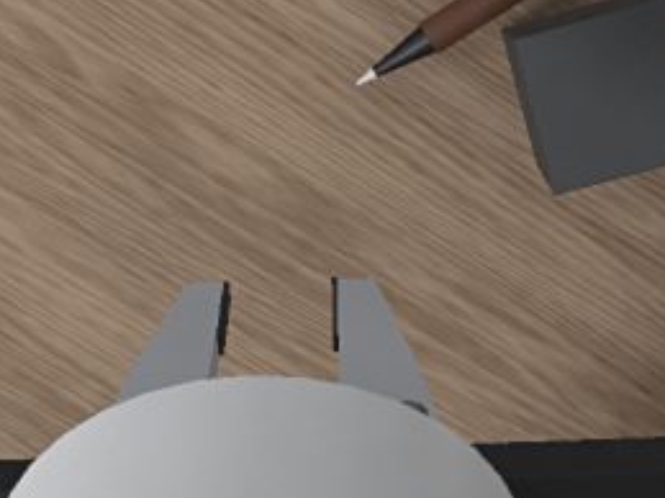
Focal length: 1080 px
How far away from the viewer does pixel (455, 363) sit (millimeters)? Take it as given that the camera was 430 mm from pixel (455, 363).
430
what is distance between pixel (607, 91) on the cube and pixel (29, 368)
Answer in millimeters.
252
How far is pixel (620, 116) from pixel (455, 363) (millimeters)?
129
